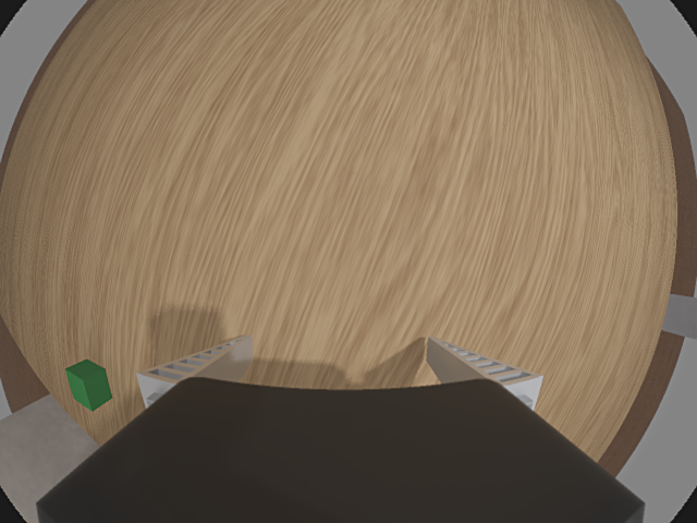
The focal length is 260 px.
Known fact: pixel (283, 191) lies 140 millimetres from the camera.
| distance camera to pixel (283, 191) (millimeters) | 140 |
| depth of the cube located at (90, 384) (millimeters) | 119 |
